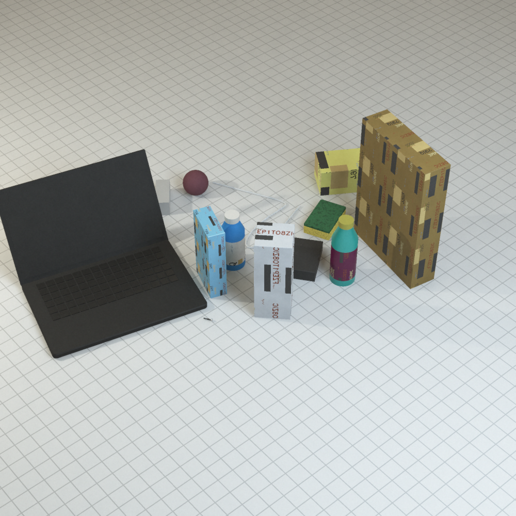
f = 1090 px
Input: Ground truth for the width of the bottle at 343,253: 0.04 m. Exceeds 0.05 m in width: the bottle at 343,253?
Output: No
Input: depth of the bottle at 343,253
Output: That's 1.65 m.
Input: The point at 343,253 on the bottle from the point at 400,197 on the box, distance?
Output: I get 0.12 m.
